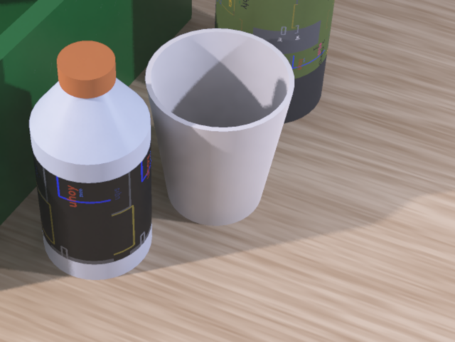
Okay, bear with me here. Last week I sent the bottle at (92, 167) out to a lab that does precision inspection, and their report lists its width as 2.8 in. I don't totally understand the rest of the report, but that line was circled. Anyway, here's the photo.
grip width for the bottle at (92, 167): 2.8 in
